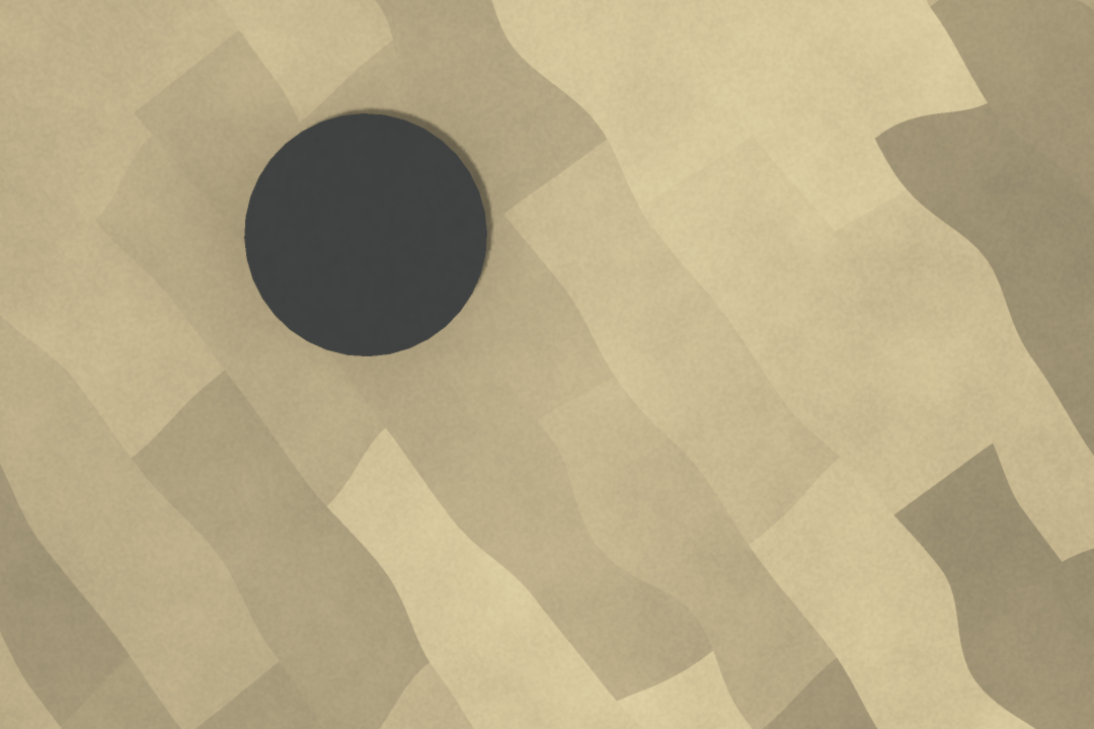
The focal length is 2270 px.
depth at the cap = 36.2 centimetres
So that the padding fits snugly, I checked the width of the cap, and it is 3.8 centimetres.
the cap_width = 3.8 centimetres
